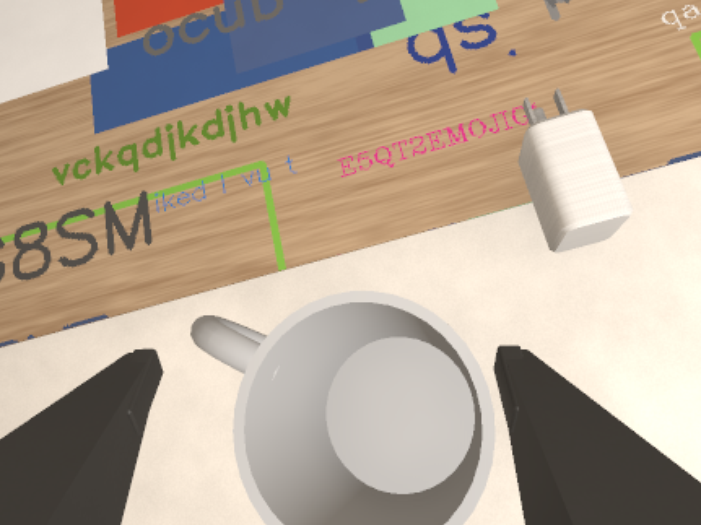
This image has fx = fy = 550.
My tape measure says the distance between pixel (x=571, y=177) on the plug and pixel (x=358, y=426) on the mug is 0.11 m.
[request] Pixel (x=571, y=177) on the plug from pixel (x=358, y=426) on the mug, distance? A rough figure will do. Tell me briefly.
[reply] 0.11 m
